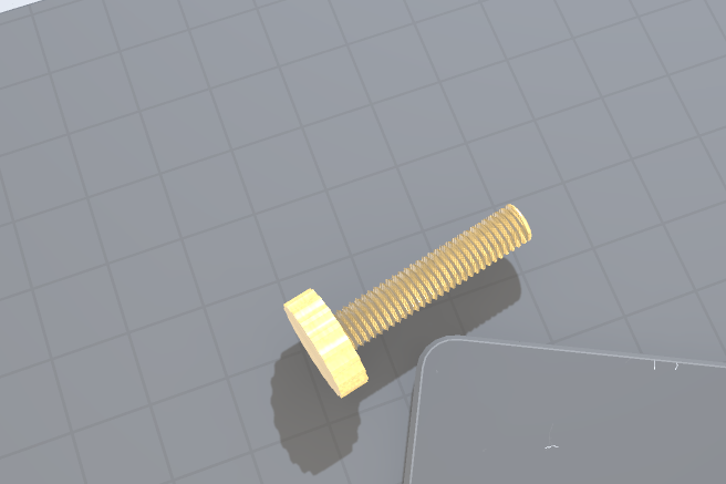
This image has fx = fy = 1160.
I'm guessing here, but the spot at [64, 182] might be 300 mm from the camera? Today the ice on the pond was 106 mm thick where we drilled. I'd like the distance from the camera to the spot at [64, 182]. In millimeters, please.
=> Close to 339 mm.
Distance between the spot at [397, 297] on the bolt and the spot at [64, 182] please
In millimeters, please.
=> Roughly 107 mm in a straight line.
